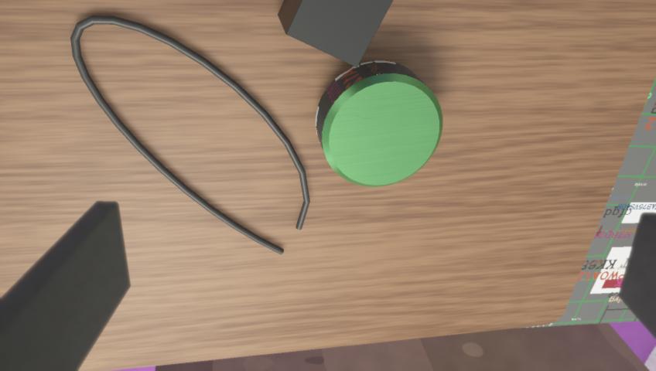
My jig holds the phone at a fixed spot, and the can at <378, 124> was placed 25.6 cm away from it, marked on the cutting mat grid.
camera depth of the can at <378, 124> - 25.6 cm.
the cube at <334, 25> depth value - 21.8 cm.
